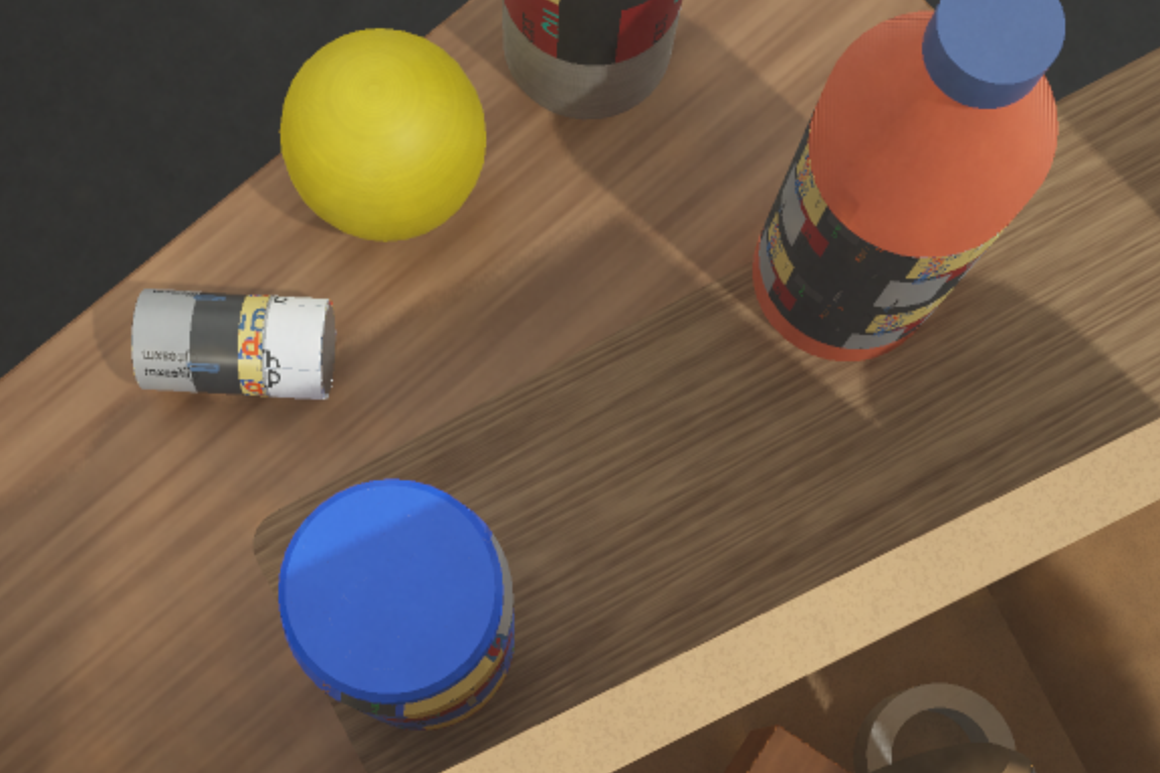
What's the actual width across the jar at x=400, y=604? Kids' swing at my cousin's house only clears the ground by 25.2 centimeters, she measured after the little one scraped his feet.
5.8 centimeters

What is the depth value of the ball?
45.6 centimeters

